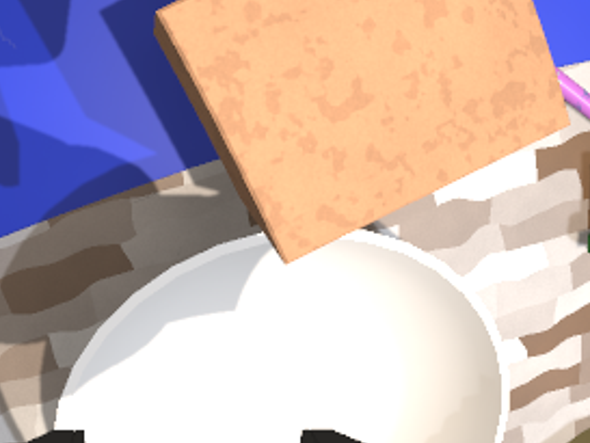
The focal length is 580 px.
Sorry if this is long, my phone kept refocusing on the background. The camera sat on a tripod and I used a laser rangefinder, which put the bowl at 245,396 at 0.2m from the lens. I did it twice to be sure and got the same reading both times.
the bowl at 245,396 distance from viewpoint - 0.2m
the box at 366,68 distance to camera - 0.116m
